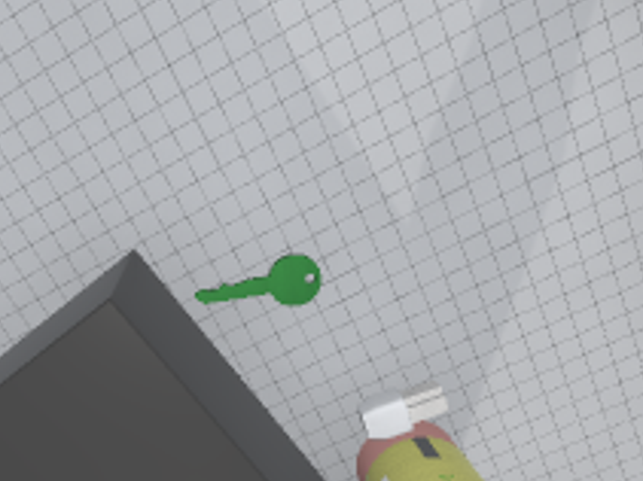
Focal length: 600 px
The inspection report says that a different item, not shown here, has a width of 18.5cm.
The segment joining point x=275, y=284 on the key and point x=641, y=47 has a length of 14.1cm.
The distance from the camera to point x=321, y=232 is 23.1cm.
